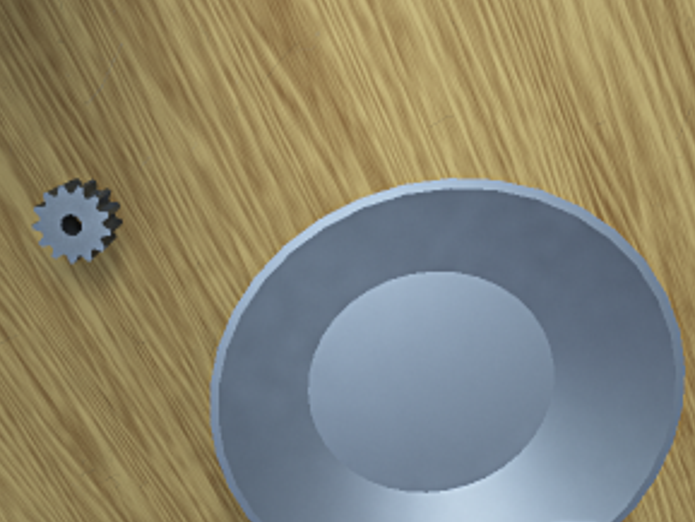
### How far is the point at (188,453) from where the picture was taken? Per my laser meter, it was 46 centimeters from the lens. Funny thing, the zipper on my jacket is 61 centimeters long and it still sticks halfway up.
46 centimeters

